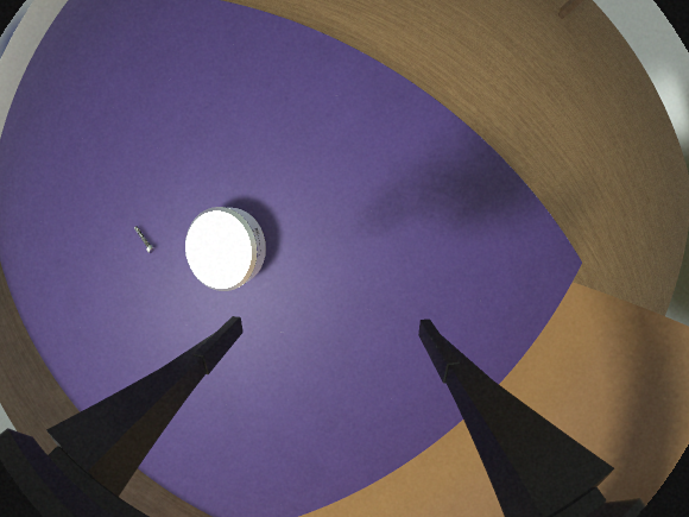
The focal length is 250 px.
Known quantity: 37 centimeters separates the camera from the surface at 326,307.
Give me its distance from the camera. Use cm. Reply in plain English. It's 37 cm away.
